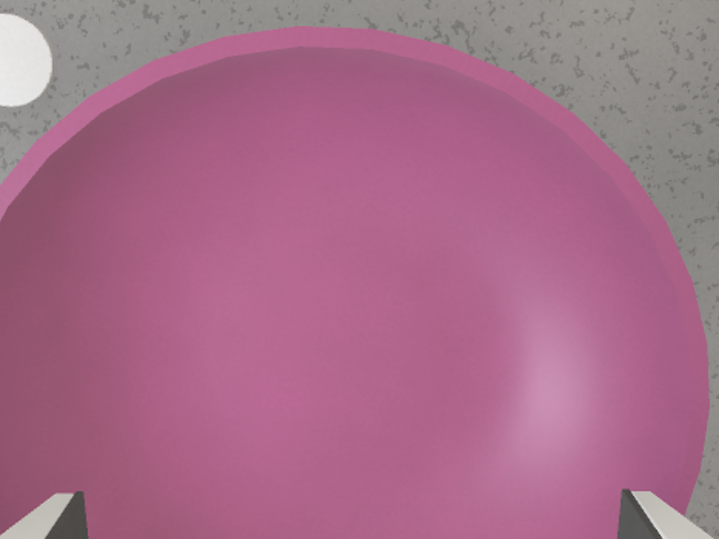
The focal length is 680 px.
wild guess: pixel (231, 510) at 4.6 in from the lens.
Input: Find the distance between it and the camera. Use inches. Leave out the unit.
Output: 6
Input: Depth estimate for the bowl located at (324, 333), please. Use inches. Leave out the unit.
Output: 5.7
